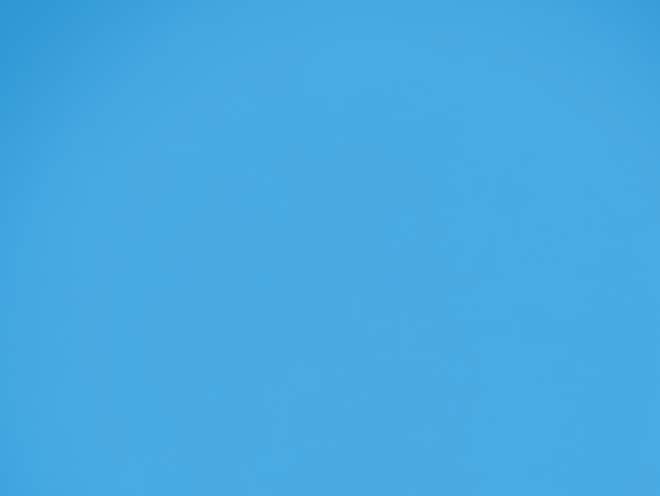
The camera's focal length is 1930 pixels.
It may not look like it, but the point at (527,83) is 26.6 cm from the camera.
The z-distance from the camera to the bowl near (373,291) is 26.1 cm.
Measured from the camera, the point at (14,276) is 25.9 cm away.
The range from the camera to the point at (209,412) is 25.8 cm.
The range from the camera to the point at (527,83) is 26.6 cm.
